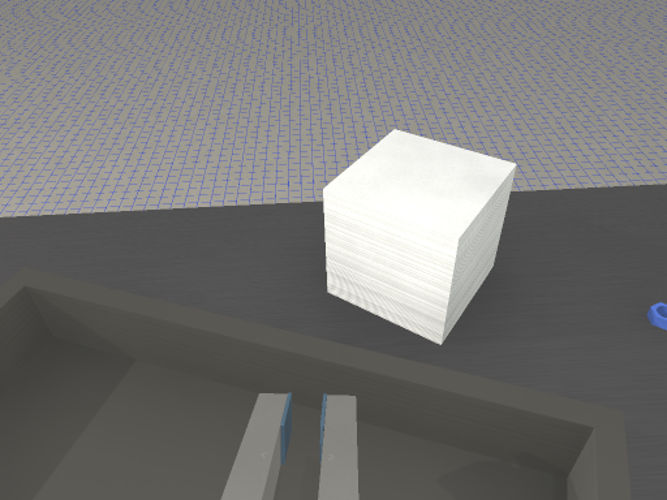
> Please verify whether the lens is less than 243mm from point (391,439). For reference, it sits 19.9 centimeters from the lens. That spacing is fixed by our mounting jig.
Yes
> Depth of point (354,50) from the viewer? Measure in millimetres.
Approximately 2982mm
